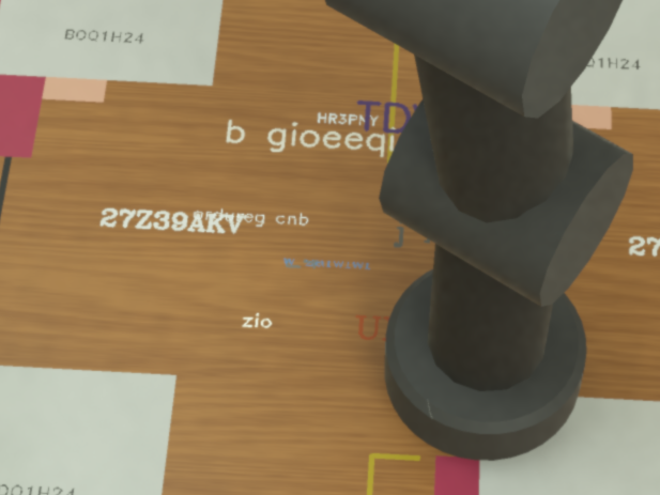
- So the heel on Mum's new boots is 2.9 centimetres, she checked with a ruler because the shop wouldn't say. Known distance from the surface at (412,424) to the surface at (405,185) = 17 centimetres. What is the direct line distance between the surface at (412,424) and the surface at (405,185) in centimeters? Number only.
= 17
